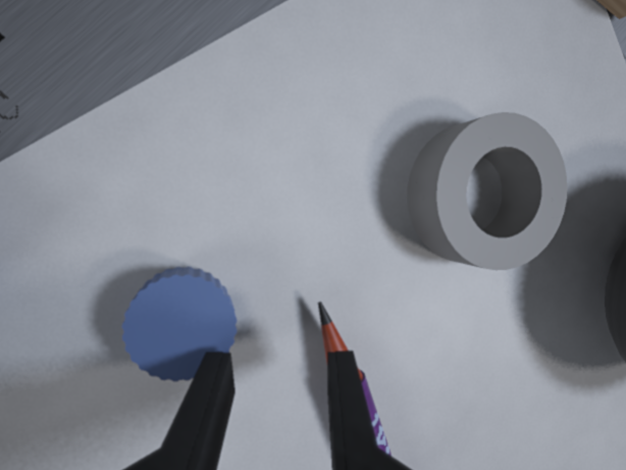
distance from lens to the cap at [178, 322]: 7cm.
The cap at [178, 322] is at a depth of 7cm.
